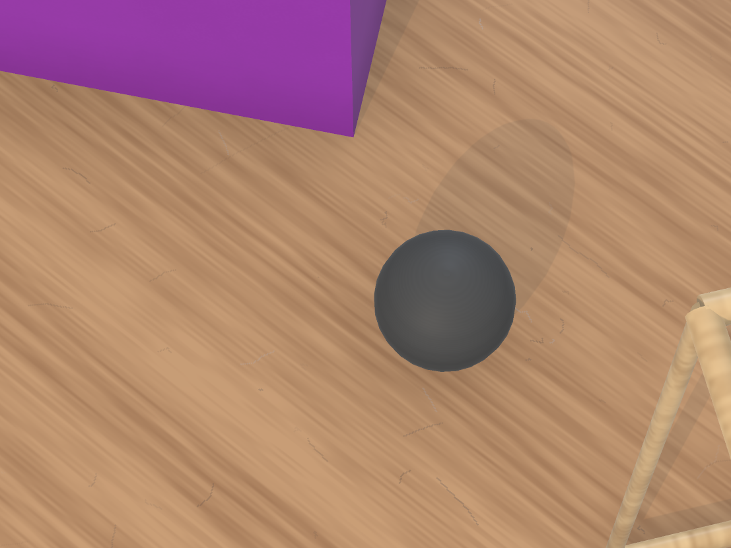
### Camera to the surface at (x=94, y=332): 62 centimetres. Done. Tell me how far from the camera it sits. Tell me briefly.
The camera is 62 centimetres from the surface at (x=94, y=332).

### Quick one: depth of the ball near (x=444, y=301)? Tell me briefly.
Depth: 58.2 centimetres.

